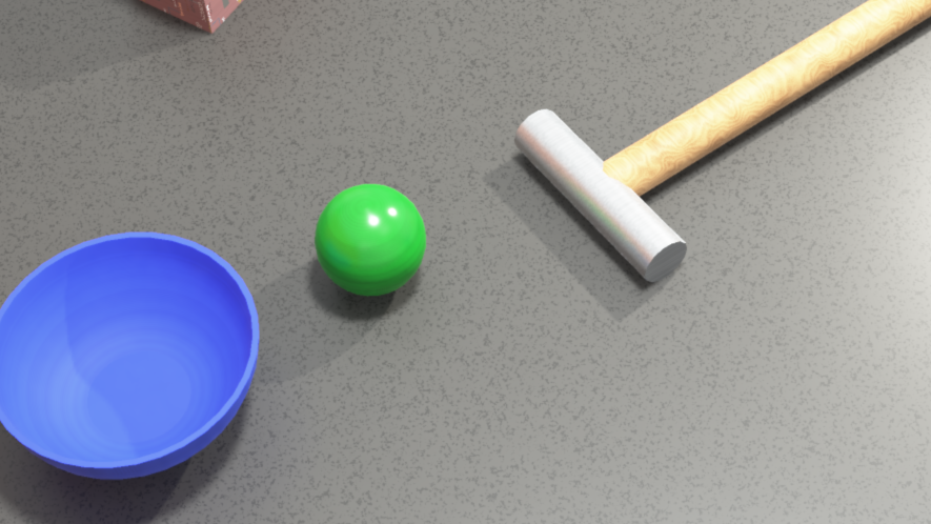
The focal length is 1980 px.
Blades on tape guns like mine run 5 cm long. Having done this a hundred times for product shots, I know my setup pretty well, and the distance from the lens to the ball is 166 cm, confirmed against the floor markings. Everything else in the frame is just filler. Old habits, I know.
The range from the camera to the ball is 166 cm.
